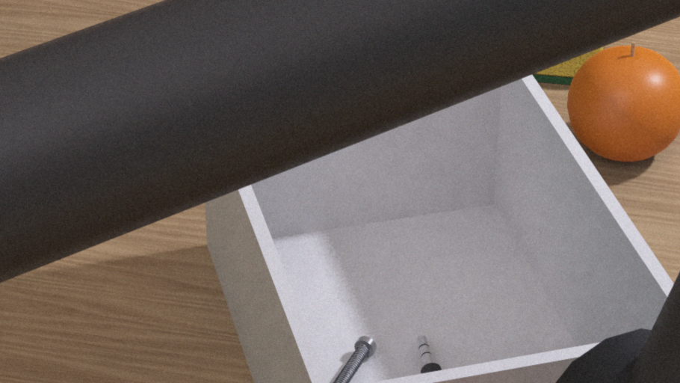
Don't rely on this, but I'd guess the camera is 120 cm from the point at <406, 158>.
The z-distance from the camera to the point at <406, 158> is 114 cm.
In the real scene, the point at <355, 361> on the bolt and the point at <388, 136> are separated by 17 cm, point to point.
